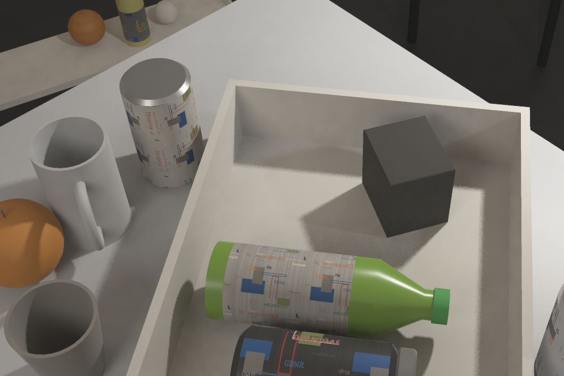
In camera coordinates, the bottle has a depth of 67 cm.
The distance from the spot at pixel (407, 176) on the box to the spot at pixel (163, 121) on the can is 23 cm.
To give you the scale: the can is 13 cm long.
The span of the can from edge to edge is 6 cm.
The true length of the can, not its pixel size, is 13 cm.
